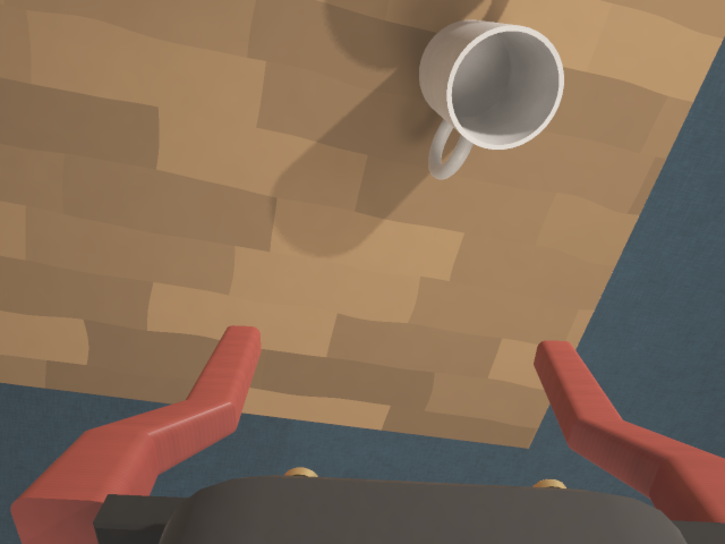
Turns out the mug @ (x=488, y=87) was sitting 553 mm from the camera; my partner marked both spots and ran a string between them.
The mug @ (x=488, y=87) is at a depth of 553 mm.
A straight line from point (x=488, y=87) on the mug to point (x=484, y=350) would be 323 mm long.
